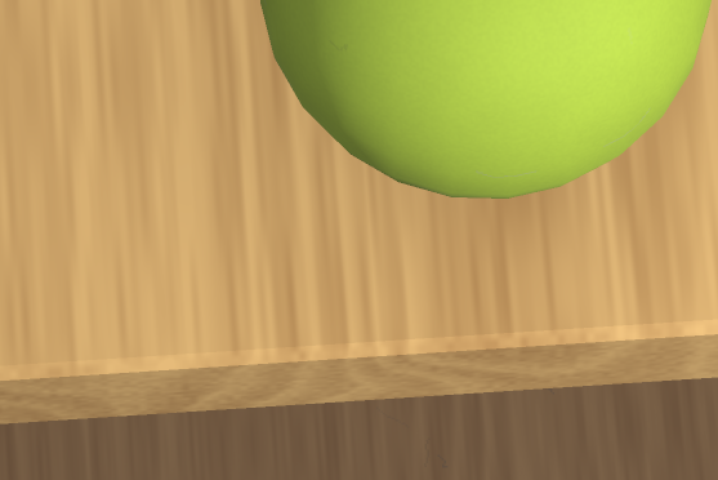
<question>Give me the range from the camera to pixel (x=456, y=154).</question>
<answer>Close to 861 mm.</answer>
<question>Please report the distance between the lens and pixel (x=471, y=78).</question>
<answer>Looks like 850 mm.</answer>
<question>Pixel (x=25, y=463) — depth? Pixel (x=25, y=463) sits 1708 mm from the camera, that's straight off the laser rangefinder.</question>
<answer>It's 1708 mm away.</answer>
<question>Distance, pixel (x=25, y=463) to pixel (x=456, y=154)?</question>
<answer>I get 860 mm.</answer>
